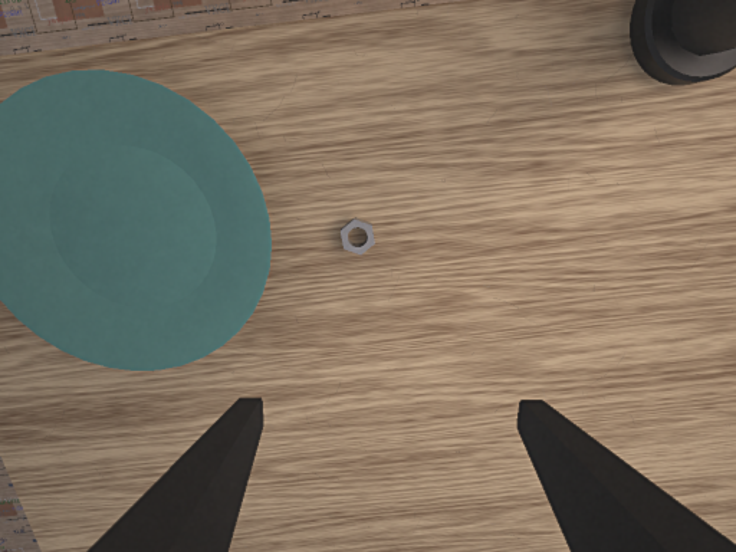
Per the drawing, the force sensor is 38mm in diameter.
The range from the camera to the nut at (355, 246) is 336mm.
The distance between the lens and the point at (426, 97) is 316mm.
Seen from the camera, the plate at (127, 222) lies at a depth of 336mm.
